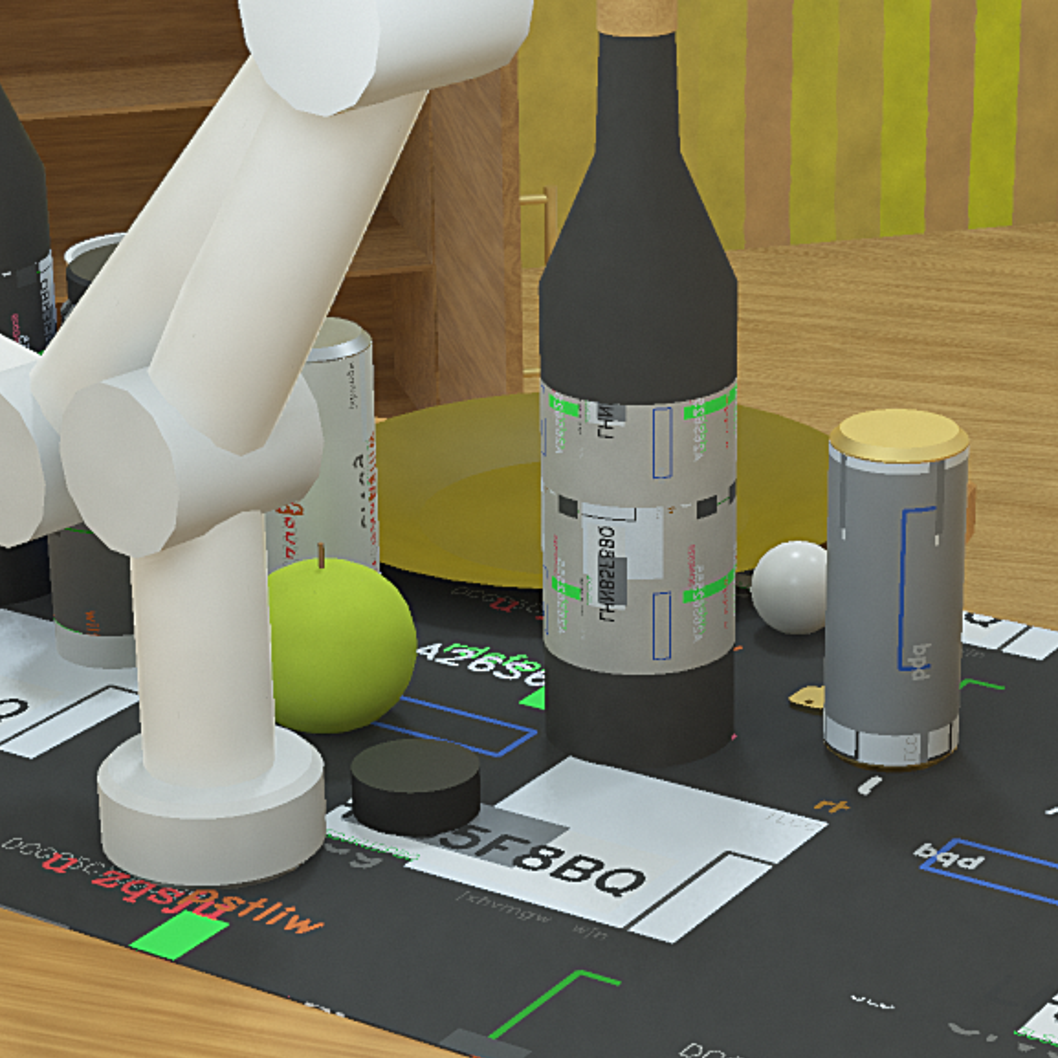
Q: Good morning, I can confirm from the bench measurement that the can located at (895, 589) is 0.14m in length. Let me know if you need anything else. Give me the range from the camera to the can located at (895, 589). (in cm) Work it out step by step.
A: Physical span ≈ 14.0 cm (as stated)
Opposite edges: (889, 771), (900, 410)
Span in the image = √((900 − 889)² + (771 − 410)²) = 361 px
Focal length ≈ 3420 px
Depth = focal length × physical span / span in the image = 3420 × 14.0 / 361 = 132.6 cm
